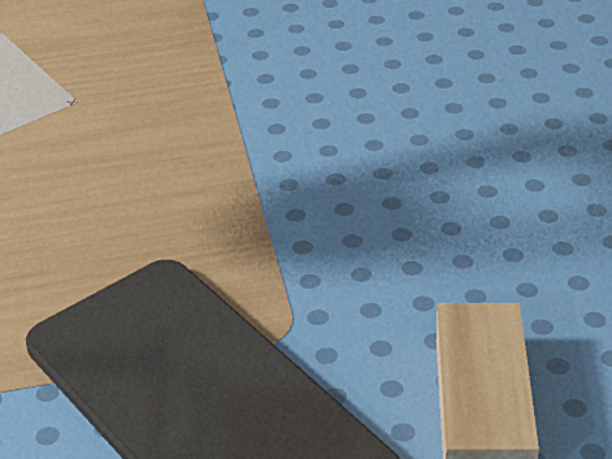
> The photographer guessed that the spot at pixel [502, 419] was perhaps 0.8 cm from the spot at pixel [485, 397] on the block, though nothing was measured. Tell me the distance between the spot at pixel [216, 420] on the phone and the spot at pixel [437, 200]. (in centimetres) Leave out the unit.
16.8
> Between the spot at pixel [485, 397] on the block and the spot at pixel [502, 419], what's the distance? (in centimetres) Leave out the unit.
1.2
